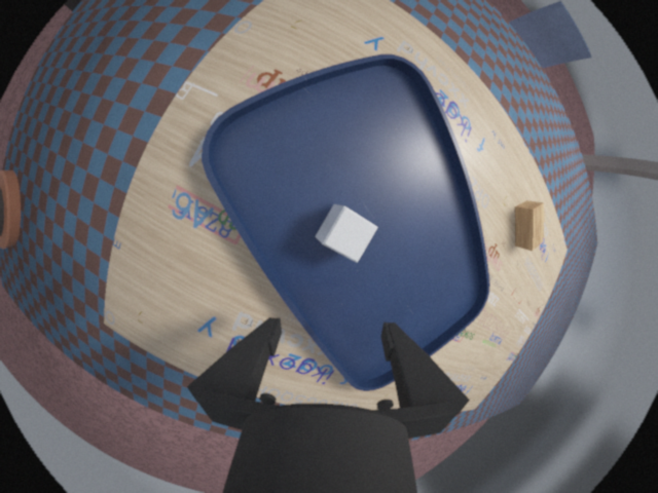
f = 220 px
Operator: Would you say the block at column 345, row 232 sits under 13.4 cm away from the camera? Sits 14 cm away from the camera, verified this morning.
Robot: No
